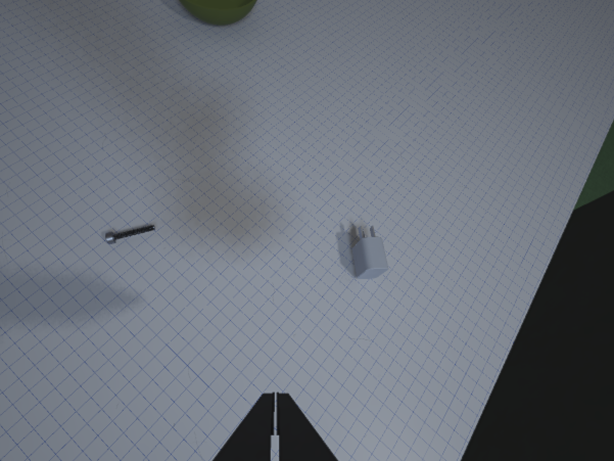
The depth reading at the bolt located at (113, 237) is 27.7 centimetres.
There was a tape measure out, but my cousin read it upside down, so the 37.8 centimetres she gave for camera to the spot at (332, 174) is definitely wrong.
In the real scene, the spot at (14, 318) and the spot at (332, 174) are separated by 32.8 centimetres, point to point.
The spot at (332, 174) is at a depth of 37 centimetres.
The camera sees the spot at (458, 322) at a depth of 32.2 centimetres.
